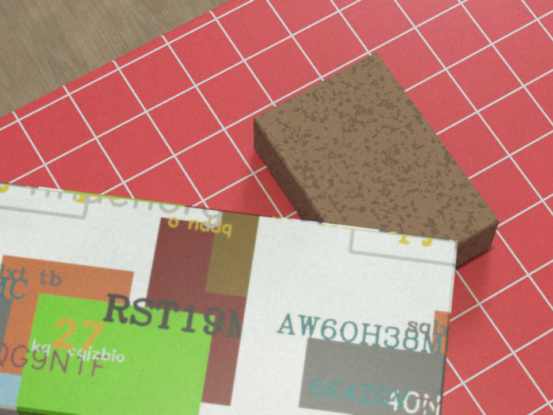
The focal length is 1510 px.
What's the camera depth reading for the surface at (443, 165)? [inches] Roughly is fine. The camera is 24 inches from the surface at (443, 165).
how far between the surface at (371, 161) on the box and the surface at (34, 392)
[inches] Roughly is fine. That's roughly 11 inches.
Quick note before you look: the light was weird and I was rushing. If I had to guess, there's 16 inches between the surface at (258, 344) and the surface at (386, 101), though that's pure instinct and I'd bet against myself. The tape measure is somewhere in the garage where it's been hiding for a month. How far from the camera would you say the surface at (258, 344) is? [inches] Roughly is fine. The camera is 15 inches from the surface at (258, 344).
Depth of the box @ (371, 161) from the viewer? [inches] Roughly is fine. Roughly 24 inches from the viewpoint.
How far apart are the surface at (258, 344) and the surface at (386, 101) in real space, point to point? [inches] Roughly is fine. About 10 inches.
